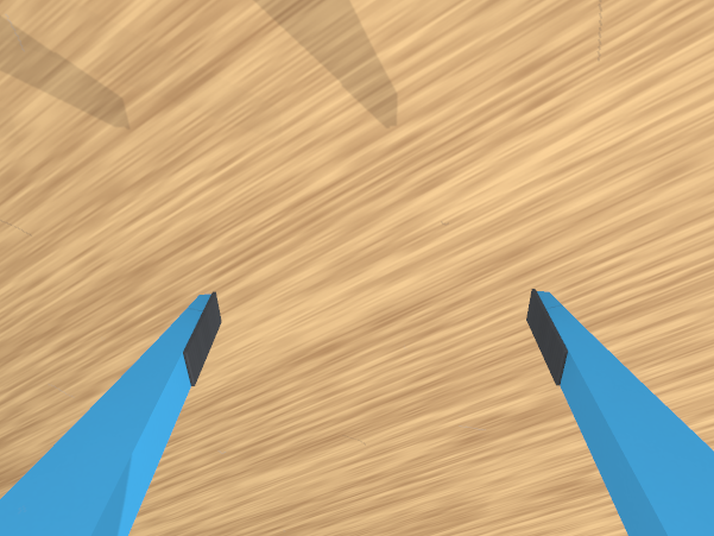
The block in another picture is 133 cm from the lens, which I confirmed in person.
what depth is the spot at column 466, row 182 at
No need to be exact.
18 cm
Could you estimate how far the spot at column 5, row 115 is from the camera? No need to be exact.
18 cm
